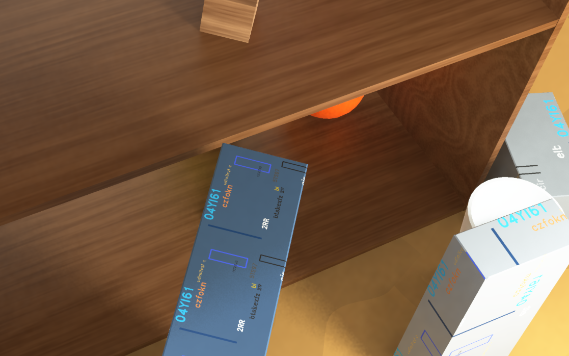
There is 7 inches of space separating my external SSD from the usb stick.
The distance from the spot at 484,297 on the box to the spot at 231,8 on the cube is 11 inches.
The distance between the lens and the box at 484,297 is 33 inches.
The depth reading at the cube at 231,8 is 31 inches.
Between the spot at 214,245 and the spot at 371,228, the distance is 16 inches.
